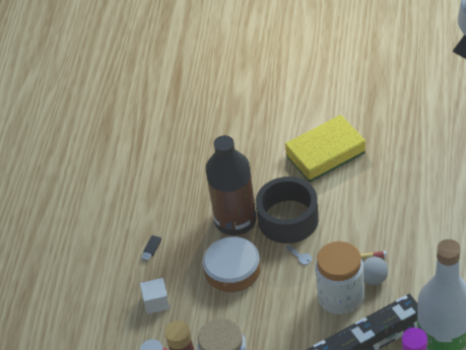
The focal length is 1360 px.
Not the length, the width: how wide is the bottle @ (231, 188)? 0.06 meters
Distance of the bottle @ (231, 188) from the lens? 2.02 meters
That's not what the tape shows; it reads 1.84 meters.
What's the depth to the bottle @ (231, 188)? 1.84 meters
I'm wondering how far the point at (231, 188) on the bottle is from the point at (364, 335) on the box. 0.27 meters
